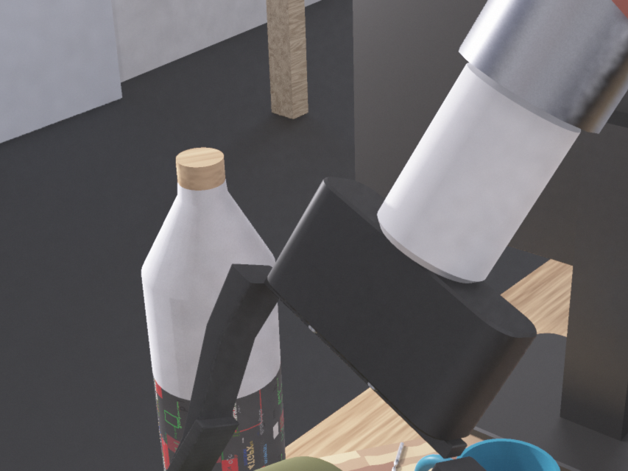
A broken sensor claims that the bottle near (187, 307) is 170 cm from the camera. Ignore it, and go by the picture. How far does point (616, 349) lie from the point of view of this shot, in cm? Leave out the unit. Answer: 90.6
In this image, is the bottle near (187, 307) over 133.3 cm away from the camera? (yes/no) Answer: no
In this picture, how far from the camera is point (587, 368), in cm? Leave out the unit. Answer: 93
